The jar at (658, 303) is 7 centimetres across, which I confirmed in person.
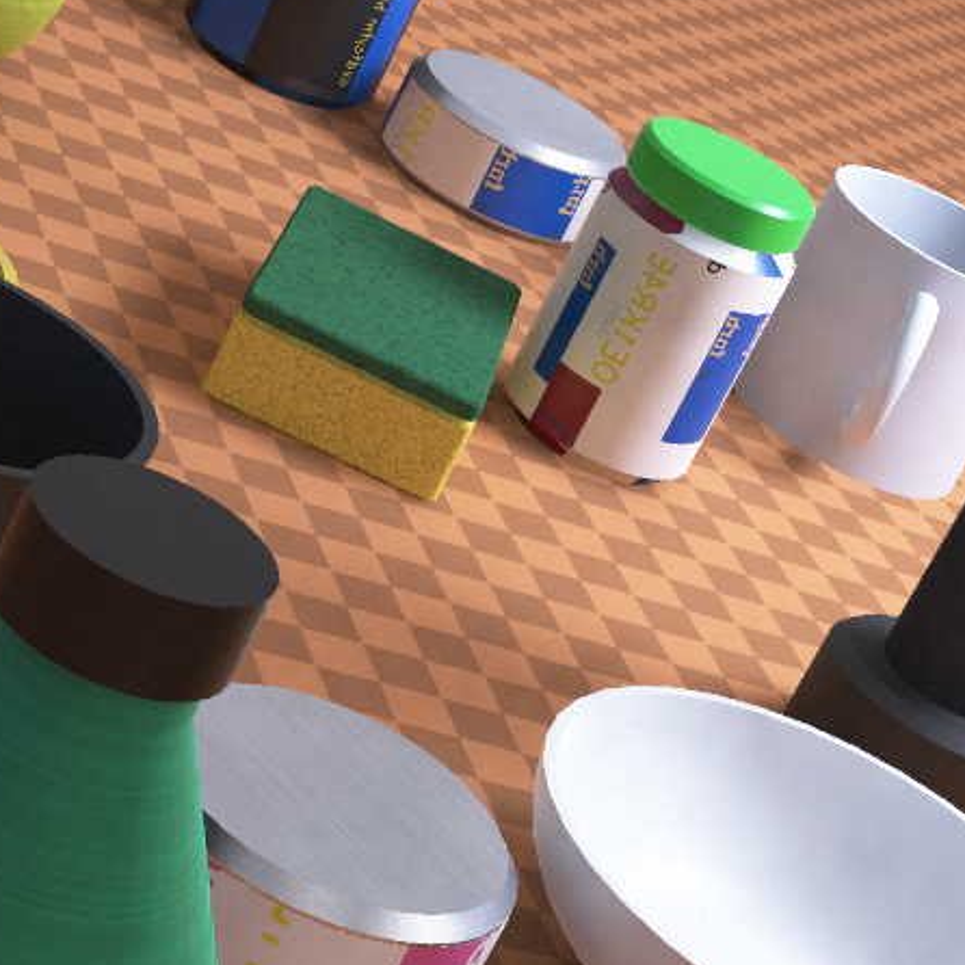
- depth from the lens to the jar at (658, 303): 111 centimetres
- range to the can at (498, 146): 129 centimetres
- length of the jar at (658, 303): 12 centimetres
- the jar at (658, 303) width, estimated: 7 centimetres
